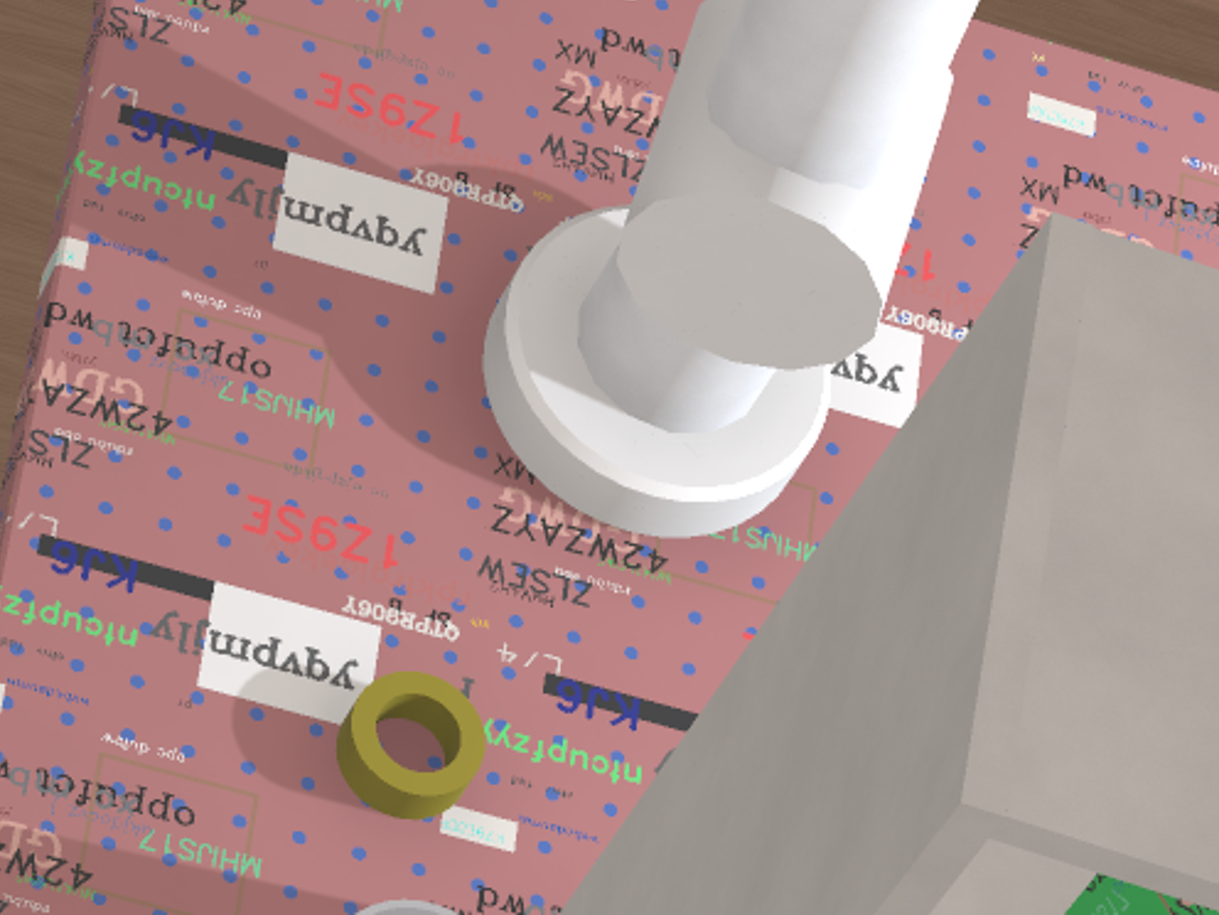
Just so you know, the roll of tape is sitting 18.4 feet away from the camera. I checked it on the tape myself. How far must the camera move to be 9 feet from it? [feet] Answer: 9.4 feet.
